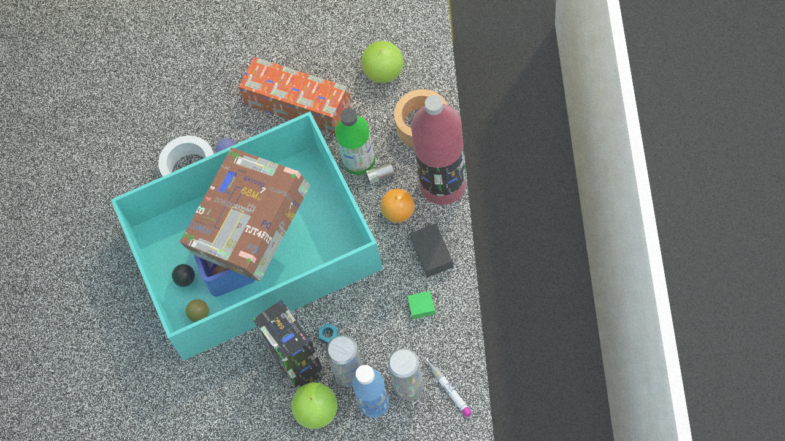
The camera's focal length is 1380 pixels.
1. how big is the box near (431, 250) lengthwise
Around 0.09 m, longest side.
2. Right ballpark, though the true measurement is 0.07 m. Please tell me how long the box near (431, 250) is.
0.07 m.
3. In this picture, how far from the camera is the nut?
1.96 m.
